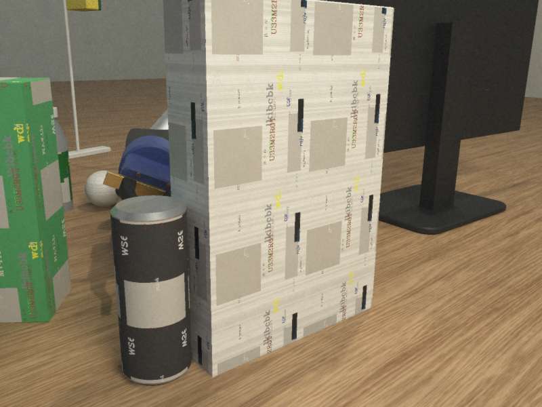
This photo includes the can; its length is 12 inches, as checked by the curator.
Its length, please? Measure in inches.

That's given as 12 inches.

